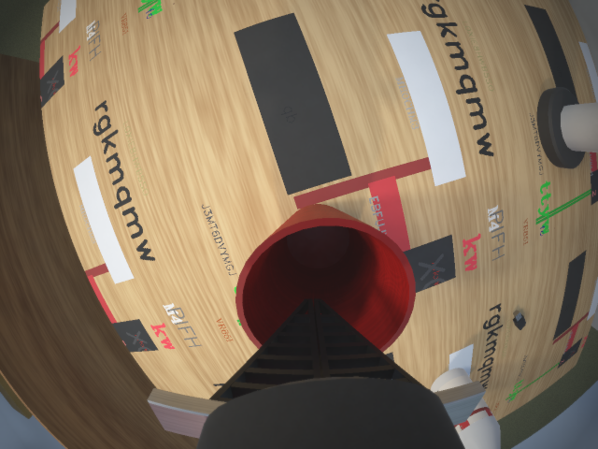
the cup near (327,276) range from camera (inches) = 7.6
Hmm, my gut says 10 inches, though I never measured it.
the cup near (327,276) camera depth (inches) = 7.6
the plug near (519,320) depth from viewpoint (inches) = 8.4
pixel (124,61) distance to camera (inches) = 6.7
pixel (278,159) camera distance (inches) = 7.5
